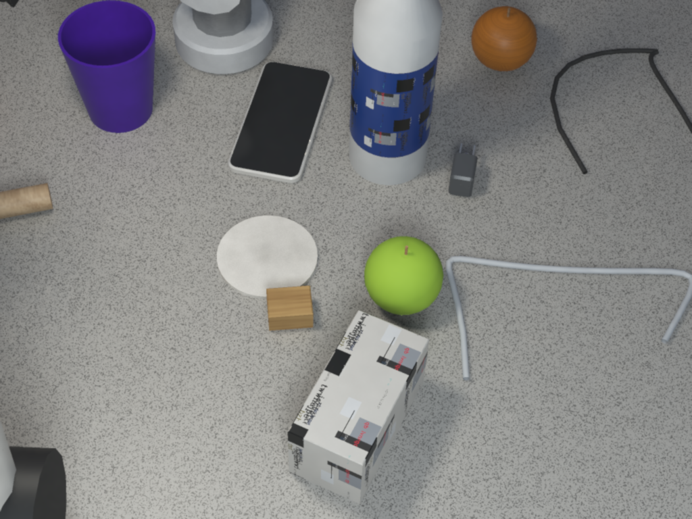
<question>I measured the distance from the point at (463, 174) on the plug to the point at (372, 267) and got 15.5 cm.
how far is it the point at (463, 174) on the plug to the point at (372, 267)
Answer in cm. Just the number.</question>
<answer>15.5</answer>
